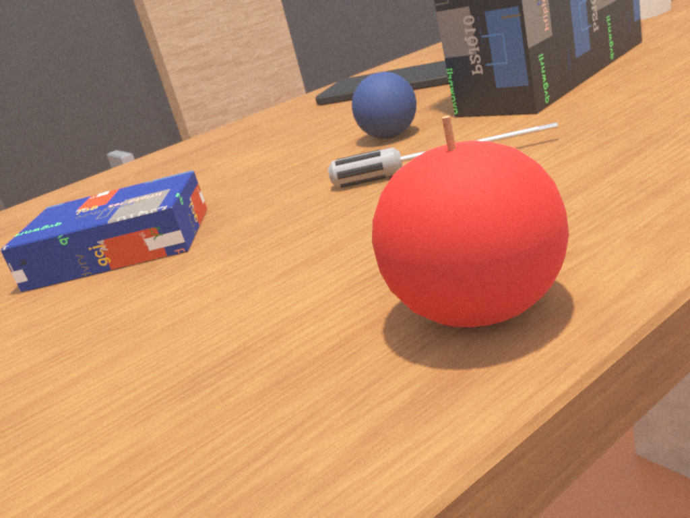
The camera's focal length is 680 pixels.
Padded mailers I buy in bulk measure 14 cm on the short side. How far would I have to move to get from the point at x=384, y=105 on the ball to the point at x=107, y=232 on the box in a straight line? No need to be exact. 19 cm
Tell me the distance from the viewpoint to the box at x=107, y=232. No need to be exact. 34 cm
